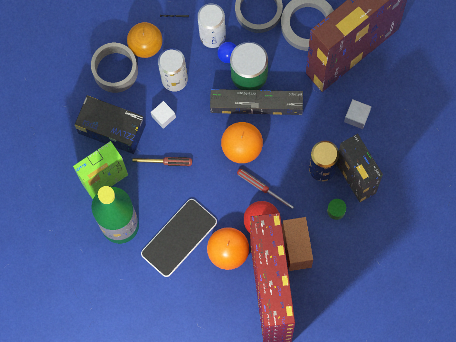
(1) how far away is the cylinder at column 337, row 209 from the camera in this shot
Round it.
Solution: approximately 3.1 m
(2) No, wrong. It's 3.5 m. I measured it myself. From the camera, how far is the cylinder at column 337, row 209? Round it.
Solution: 3.5 m
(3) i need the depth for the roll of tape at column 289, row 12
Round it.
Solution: approximately 3.6 m
